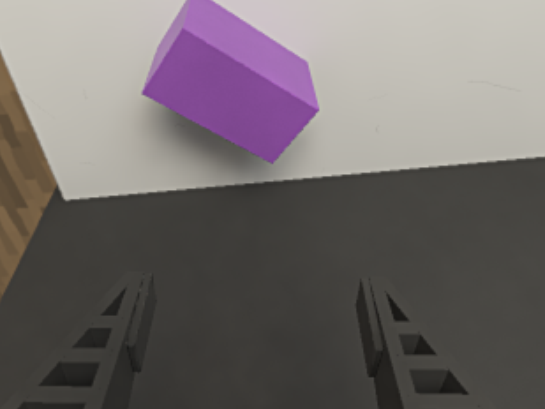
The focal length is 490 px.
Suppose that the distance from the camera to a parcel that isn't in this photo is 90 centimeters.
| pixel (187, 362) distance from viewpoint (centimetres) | 24.5 |
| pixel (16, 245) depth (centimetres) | 167.1 |
